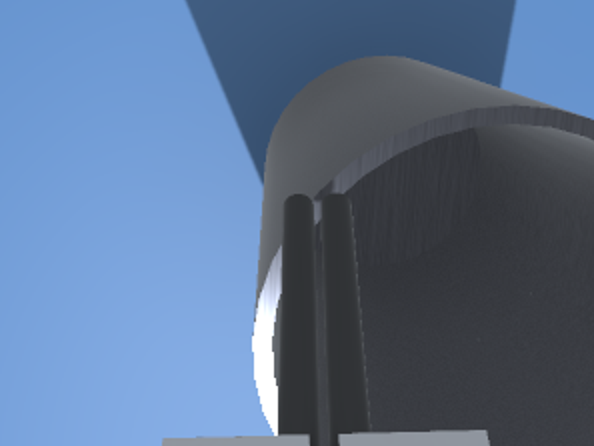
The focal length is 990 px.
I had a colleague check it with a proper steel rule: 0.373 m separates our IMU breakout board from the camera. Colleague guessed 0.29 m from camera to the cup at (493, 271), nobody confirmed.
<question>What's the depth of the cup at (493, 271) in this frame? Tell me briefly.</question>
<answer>Its depth is about 0.224 m.</answer>
